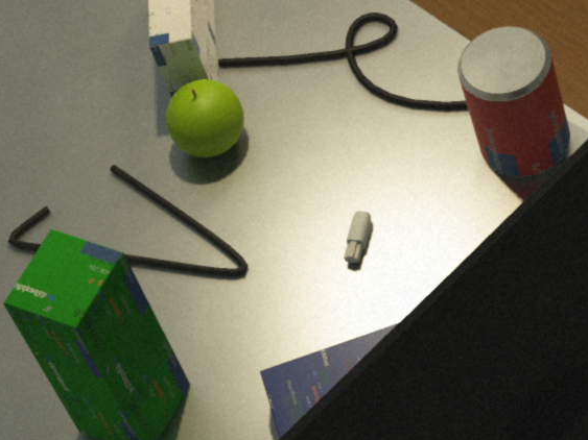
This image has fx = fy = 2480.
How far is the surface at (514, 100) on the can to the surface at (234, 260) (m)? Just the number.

0.27

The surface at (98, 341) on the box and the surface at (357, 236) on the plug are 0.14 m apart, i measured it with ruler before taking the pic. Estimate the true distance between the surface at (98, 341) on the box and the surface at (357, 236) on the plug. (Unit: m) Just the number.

0.14

